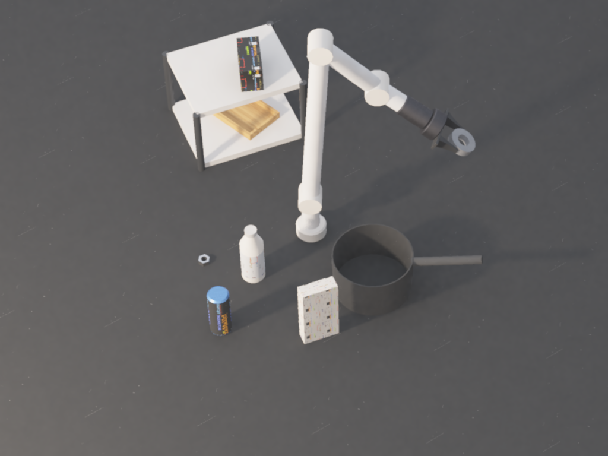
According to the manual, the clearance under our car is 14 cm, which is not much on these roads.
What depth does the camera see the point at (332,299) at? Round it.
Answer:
Approx. 475 cm.
